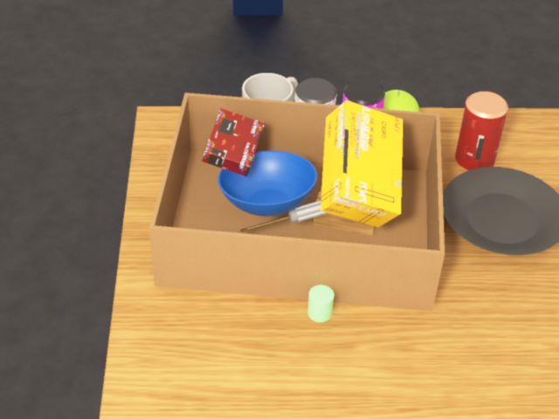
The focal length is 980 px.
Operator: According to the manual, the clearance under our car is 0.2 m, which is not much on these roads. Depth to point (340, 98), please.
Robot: The depth is 3.01 m.
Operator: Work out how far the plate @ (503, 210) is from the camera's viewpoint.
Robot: The plate @ (503, 210) sits about 1.54 m away.
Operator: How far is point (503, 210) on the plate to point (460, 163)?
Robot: 0.12 m or so.
